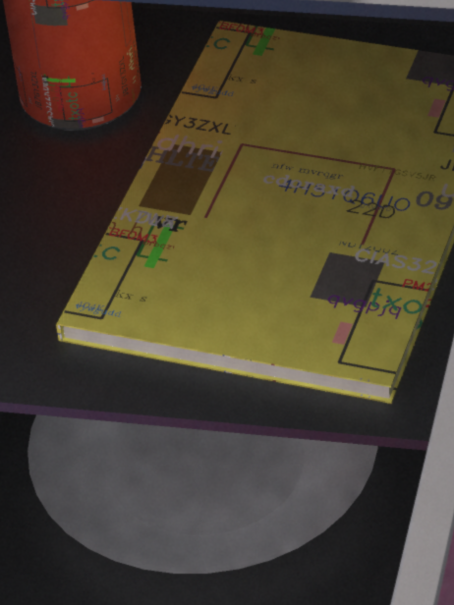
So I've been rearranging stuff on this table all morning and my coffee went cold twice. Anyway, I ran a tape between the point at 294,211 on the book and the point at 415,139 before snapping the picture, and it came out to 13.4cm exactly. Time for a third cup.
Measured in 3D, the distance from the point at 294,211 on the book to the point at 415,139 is 13.4cm.
